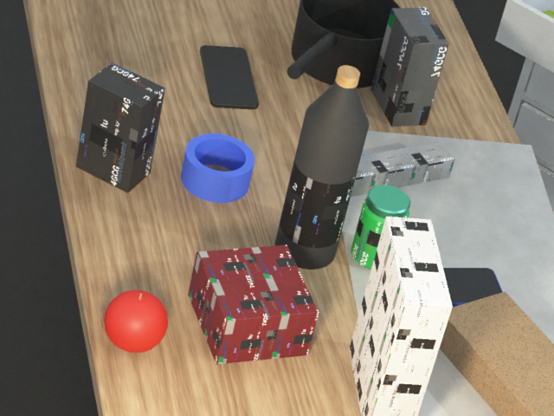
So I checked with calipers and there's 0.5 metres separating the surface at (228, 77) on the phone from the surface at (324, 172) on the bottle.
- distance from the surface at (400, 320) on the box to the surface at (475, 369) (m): 0.3
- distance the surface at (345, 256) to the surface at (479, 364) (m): 0.3
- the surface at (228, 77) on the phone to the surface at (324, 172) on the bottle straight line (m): 0.5
